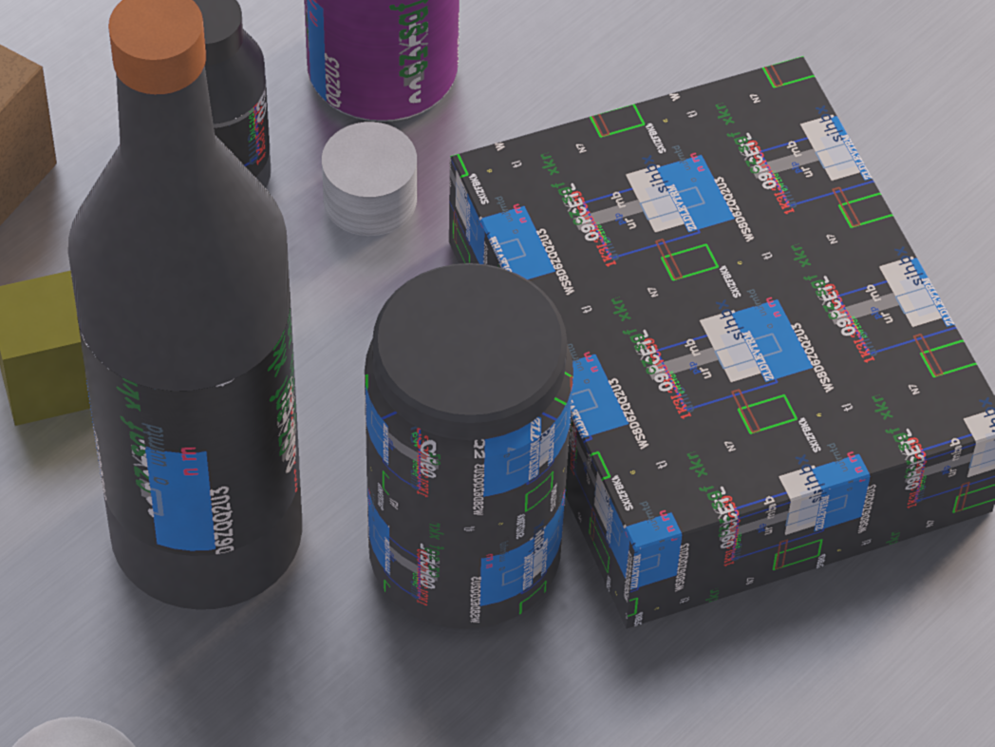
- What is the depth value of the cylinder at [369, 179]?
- 132.6 cm
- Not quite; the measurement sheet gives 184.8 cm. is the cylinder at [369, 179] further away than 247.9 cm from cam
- Nope
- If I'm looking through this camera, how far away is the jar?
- 157.1 cm
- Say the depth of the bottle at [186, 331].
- 151.4 cm
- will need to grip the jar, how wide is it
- 10.2 cm
